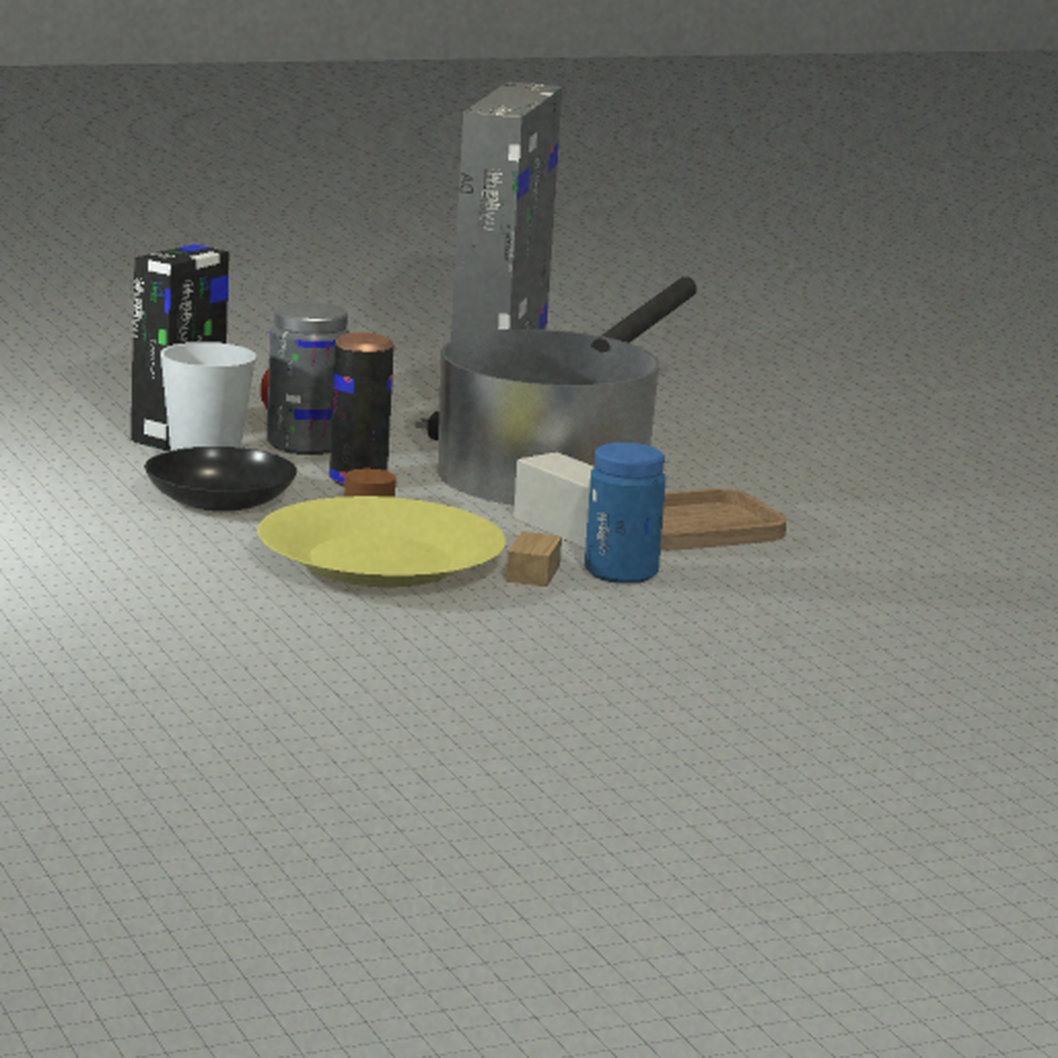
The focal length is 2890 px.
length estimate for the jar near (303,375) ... 0.14 m
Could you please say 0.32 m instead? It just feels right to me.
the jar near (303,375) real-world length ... 0.14 m
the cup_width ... 0.07 m
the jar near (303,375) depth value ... 2.67 m
